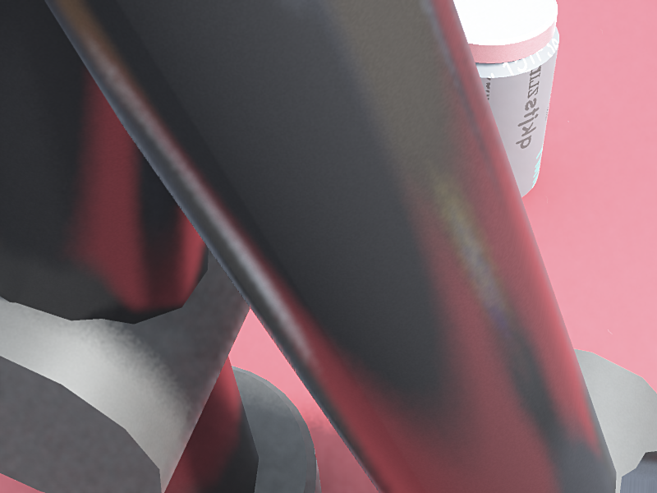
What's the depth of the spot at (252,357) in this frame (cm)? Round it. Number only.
45

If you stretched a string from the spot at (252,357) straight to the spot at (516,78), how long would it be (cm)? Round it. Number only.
21

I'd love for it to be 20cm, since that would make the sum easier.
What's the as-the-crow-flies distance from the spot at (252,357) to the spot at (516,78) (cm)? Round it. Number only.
21

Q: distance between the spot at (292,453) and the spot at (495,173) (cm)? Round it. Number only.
23

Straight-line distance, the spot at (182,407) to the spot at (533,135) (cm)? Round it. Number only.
30

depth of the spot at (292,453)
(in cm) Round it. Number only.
37

